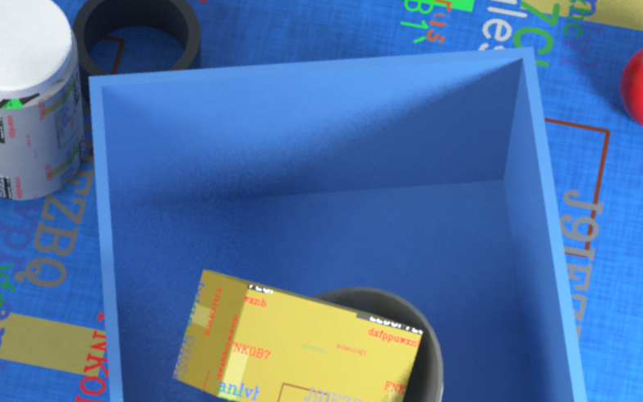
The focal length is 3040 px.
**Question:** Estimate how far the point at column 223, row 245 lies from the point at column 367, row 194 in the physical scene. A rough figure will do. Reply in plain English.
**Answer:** The segment joining the point at column 367, row 194 and the point at column 223, row 245 has a length of 11 centimetres.

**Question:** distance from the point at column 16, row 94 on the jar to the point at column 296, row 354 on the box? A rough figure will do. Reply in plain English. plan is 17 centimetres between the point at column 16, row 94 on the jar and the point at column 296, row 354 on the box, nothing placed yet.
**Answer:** Going straight from the point at column 16, row 94 on the jar to the point at column 296, row 354 on the box covers 29 centimetres.

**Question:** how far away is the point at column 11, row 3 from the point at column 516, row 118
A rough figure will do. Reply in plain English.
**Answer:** Straight-line distance, the point at column 516, row 118 to the point at column 11, row 3: 36 centimetres.

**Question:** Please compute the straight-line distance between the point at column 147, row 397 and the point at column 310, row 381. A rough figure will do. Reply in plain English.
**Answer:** Between the point at column 147, row 397 and the point at column 310, row 381, the distance is 22 centimetres.

